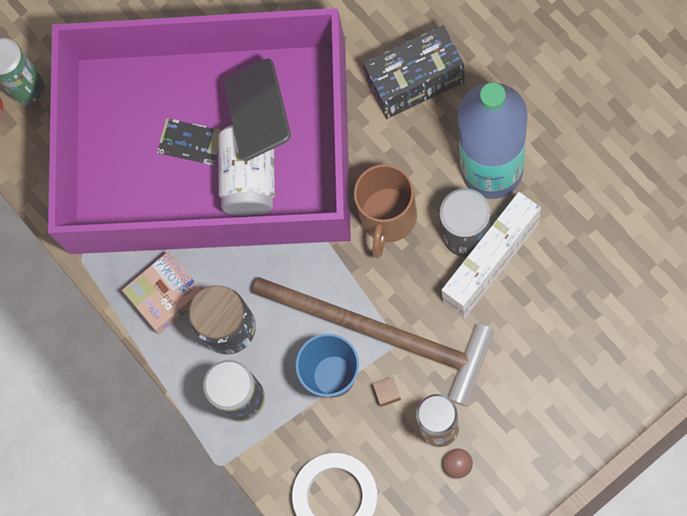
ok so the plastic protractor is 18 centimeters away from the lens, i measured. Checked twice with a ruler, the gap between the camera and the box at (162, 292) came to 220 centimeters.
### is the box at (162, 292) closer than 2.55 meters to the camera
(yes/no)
Yes

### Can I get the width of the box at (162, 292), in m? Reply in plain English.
The box at (162, 292) has a width of 0.08 meters.

